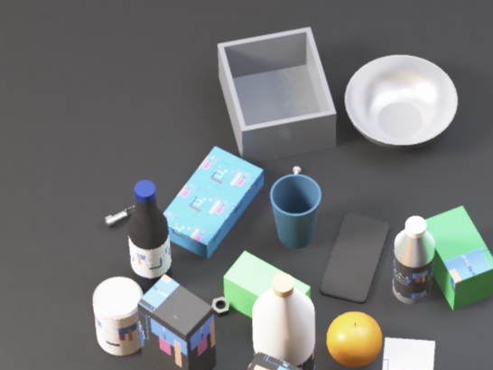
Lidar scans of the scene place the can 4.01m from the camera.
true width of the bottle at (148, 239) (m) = 0.06
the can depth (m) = 4.01
